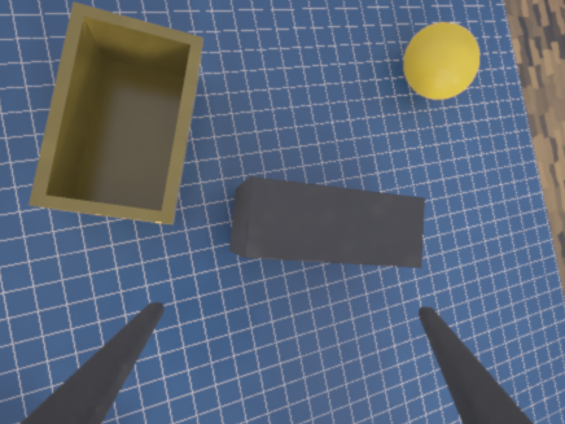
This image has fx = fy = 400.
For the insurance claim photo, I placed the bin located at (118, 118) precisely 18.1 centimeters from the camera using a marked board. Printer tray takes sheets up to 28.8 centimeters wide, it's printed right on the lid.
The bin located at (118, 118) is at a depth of 18.1 centimeters.
